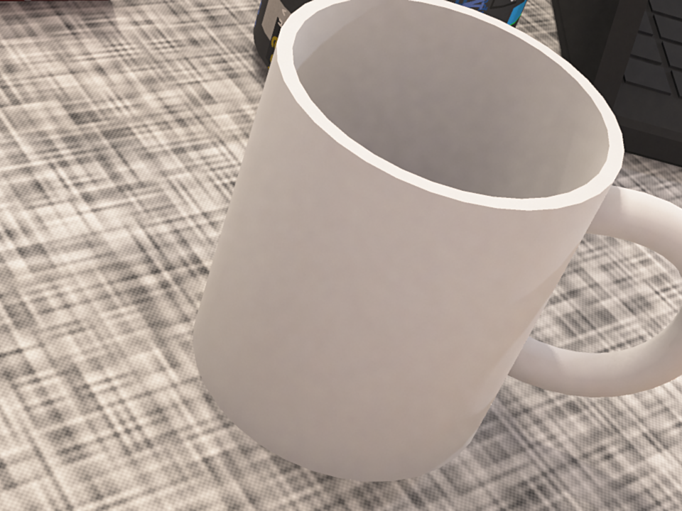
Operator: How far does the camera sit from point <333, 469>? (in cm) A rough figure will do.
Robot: Point <333, 469> sits about 25 centimetres away.
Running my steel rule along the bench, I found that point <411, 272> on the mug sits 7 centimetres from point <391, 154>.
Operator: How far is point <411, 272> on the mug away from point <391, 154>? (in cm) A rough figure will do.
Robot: Straight line: 7 centimetres.
